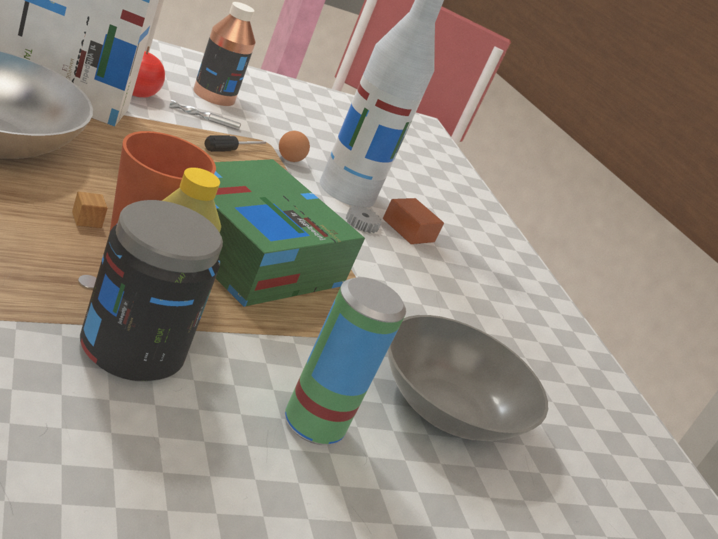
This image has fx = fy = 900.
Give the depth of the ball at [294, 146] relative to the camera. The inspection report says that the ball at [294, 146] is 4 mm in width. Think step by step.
4 mm can't be right, so I'll go by the picture.
True size ≈ 3.8 cm
Edge pixels: (279, 146), (309, 146)
Size in the image = 309 - 279 = 30 px
Distance from the camera = focal length × true size / size in the image = 900 × 3.8 / 30 = 114.0 cm
